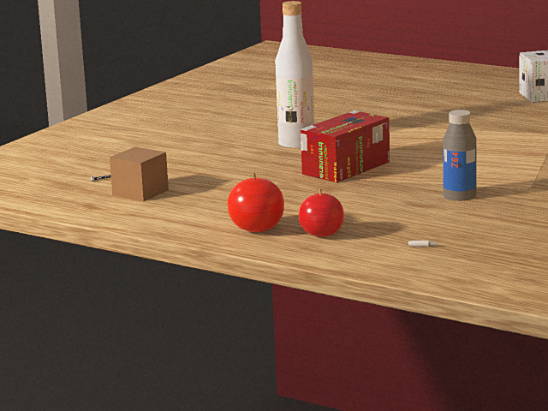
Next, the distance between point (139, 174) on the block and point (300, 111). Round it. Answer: 34cm
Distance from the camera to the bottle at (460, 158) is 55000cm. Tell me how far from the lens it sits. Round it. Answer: Roughly 233cm. The 55000cm figure must have the wrong number or unit.
